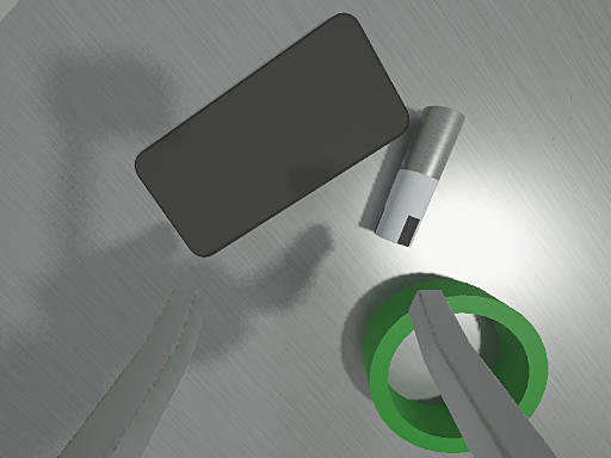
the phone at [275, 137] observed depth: 15 cm
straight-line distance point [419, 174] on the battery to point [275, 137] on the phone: 8 cm
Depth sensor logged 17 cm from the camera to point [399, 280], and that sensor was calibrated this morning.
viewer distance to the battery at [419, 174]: 14 cm
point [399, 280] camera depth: 17 cm
